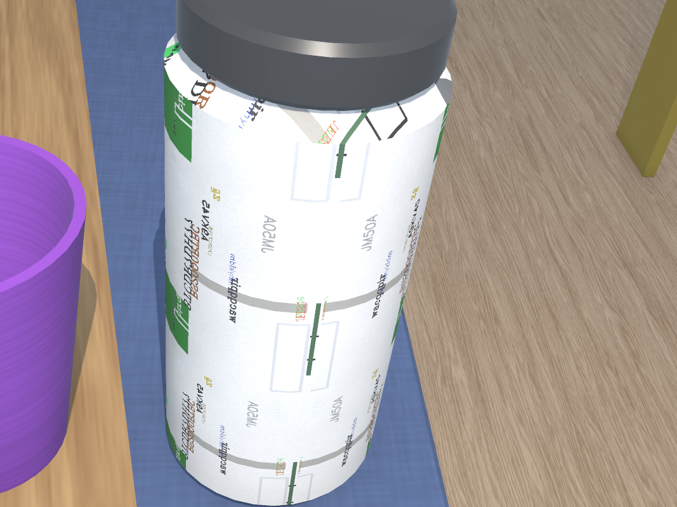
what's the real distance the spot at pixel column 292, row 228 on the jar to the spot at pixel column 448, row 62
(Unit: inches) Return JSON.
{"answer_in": 93}

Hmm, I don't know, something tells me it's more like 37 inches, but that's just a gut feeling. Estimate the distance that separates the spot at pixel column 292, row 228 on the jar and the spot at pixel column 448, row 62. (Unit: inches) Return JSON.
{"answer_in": 93}

